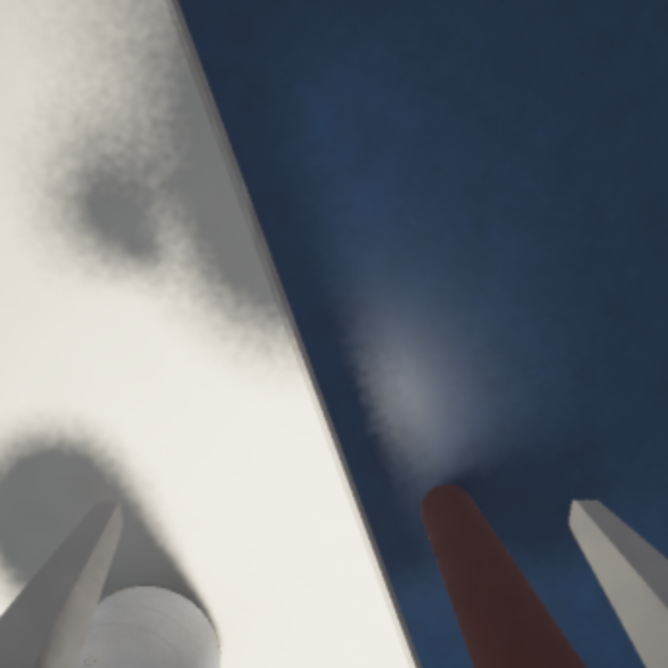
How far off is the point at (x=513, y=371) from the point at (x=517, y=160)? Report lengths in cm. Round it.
34 cm.
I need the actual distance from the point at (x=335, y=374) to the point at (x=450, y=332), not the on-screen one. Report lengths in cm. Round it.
20 cm.
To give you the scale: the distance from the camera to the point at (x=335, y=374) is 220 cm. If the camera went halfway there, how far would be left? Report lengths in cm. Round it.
110 cm.
